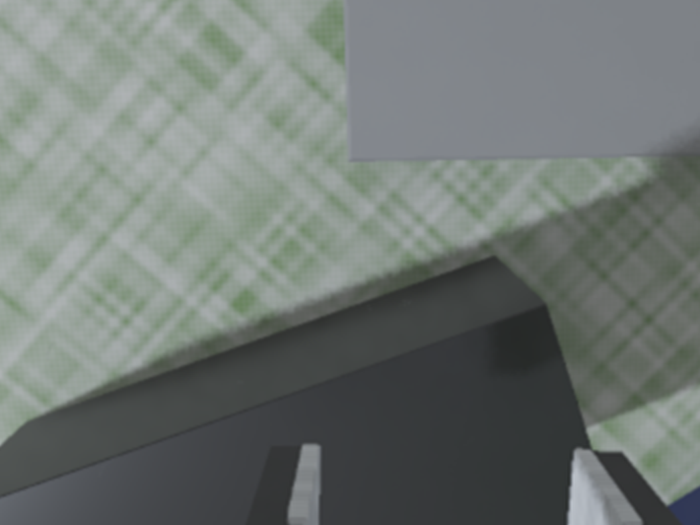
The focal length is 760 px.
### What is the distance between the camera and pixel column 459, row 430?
14.6 cm

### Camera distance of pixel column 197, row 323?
19.9 cm

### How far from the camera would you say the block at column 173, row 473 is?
14.8 cm

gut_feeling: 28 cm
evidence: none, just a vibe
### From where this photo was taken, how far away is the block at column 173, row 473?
14.8 cm

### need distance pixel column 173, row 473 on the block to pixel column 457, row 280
7.9 cm

